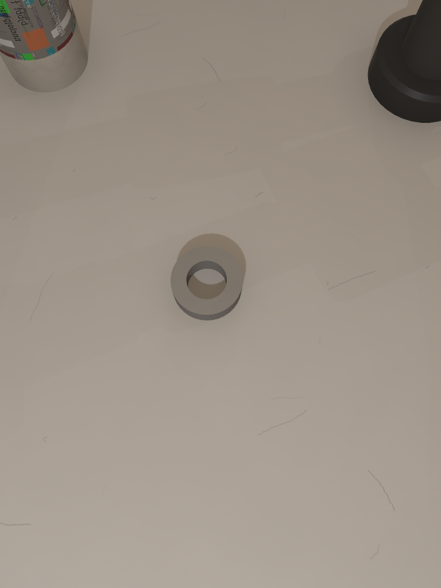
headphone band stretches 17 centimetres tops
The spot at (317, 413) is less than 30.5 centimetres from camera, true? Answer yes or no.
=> no
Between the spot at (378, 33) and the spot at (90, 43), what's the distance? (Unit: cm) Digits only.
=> 28.3
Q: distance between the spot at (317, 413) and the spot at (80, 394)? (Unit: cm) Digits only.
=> 18.4
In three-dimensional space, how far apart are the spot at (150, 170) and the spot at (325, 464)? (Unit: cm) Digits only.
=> 28.4
